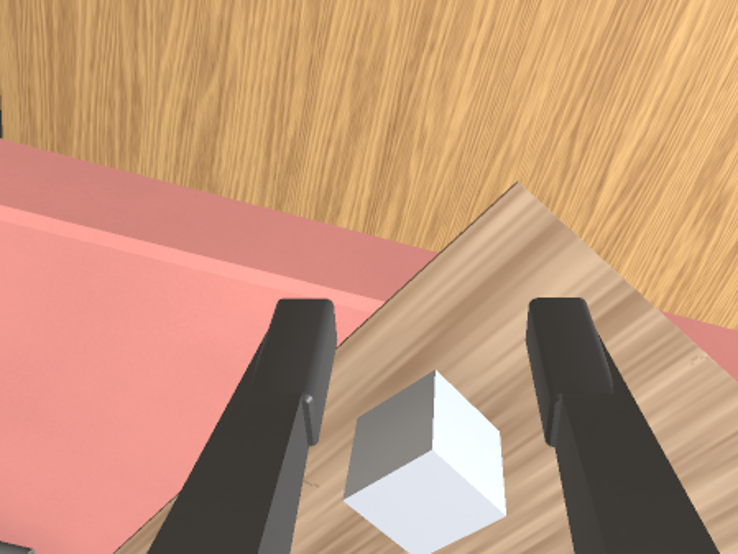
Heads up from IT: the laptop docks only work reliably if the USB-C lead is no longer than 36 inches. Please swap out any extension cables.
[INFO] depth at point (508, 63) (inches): 28
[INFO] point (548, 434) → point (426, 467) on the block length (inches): 2
